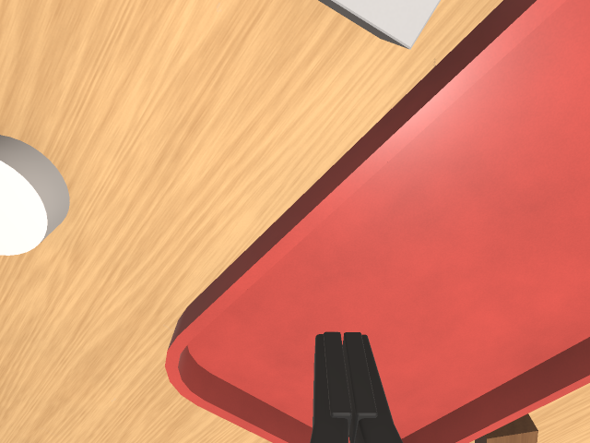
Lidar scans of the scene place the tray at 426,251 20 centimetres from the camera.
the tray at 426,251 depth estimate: 20 centimetres
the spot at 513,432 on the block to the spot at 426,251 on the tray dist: 16 centimetres
